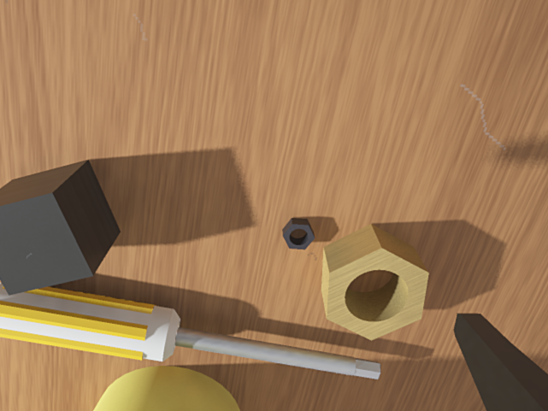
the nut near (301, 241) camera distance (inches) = 6
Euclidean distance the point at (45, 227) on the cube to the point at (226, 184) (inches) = 2
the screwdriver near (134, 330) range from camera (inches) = 6
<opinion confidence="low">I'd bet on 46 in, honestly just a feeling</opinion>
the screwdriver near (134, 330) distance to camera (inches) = 6
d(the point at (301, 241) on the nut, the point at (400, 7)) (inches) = 3
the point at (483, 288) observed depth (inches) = 7
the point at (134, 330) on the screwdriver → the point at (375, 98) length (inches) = 4
